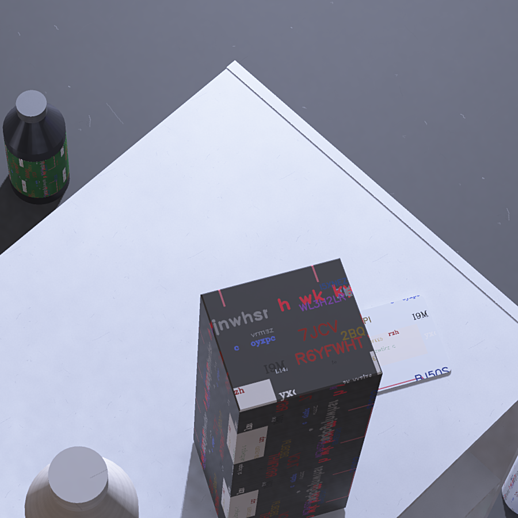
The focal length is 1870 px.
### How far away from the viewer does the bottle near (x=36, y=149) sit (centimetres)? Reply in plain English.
I'd estimate 184.4 centimeters.

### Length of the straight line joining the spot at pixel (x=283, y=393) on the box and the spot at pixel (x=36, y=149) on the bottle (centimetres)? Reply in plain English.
It comes to 96.7 centimeters.

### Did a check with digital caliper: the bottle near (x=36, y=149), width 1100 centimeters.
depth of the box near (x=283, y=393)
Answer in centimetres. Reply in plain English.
The depth is 91.1 centimeters.

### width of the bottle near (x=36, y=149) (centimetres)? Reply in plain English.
About 6.1 centimeters, going by the photo. Is 1100 centimeters a typo?

